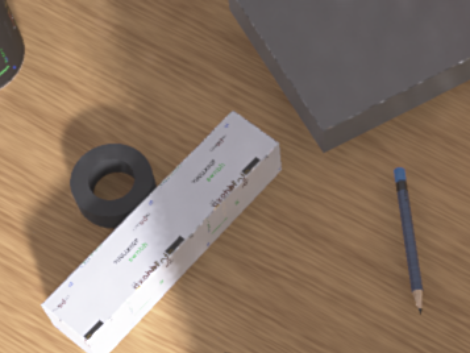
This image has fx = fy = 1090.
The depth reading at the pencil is 74.8 centimetres.
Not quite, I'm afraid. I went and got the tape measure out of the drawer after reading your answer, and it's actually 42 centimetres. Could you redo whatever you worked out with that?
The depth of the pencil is 42 centimetres.
